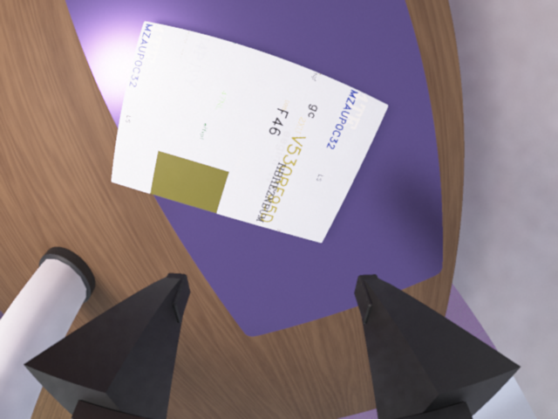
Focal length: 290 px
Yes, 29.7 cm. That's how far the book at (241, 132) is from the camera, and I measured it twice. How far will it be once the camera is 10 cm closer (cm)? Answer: 19.7 cm.
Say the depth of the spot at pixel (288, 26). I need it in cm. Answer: Approximately 26.2 cm.
